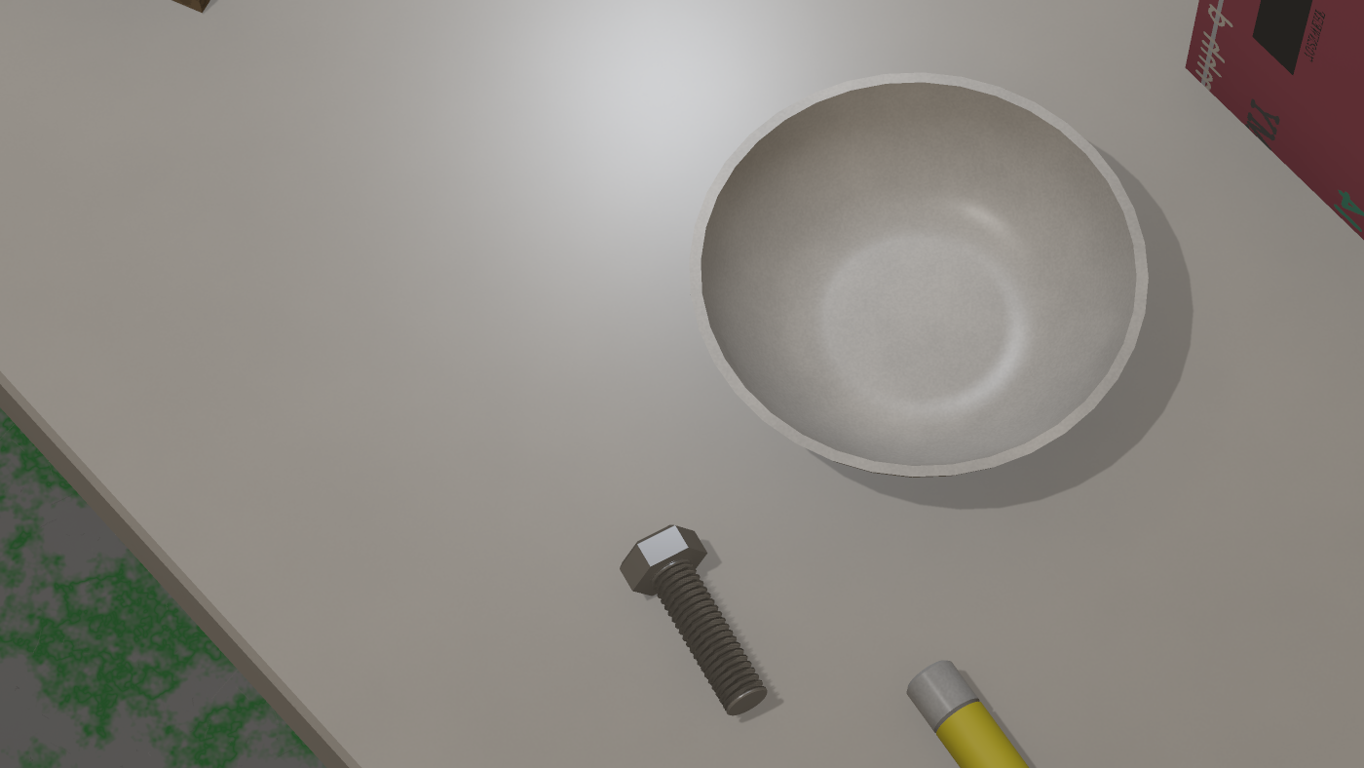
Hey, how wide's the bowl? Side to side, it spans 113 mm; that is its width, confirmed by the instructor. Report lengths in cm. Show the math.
Actual span ≈ 11.3 cm (given)
No estimate is needed, so the answer is 11.3 cm.
